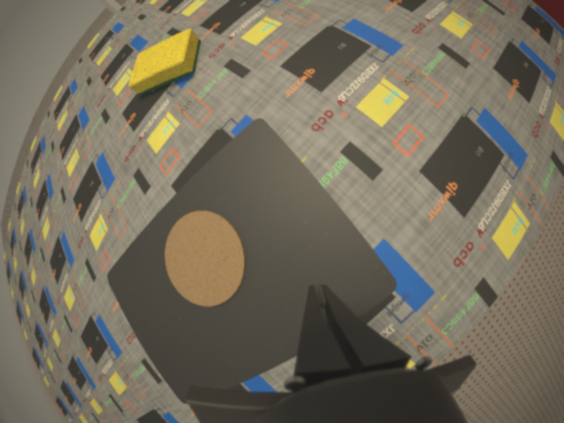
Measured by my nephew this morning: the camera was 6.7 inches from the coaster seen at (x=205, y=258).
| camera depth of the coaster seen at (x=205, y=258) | 6.7 inches |
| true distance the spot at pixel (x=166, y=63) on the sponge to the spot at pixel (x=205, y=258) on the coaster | 7.2 inches |
